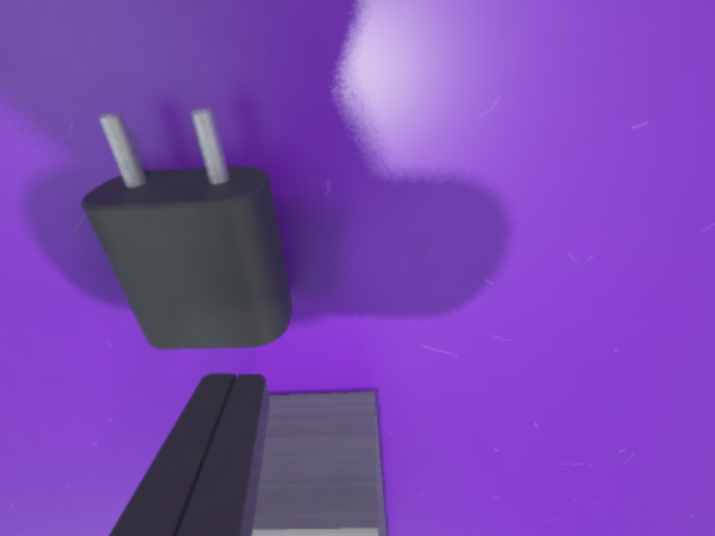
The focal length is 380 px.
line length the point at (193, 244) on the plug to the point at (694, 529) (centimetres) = 27.4
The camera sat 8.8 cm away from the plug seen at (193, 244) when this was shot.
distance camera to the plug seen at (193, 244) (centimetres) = 8.8
